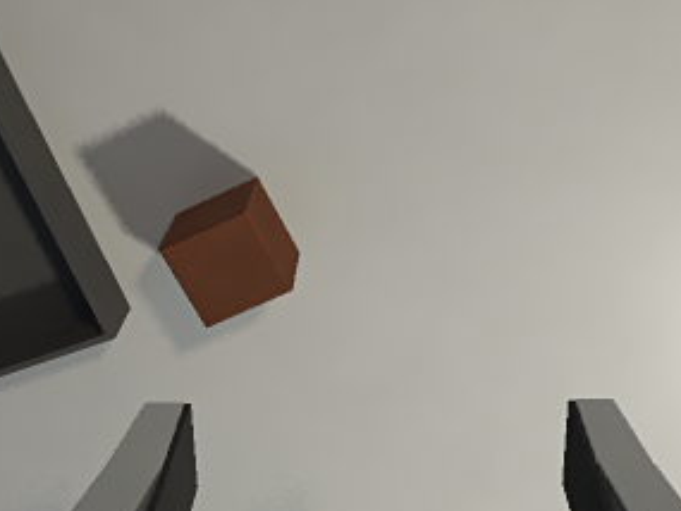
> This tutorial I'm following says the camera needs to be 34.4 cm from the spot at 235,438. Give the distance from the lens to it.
~33.4 cm
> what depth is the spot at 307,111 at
~28.6 cm
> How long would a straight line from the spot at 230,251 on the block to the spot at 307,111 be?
~4.8 cm
